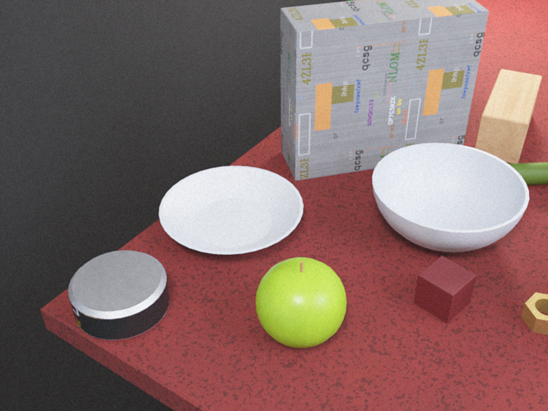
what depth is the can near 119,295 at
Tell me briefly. 56.6 centimetres from the camera.
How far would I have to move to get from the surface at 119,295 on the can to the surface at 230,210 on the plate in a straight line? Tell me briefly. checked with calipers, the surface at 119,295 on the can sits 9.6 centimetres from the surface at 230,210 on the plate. 9.6 centimetres
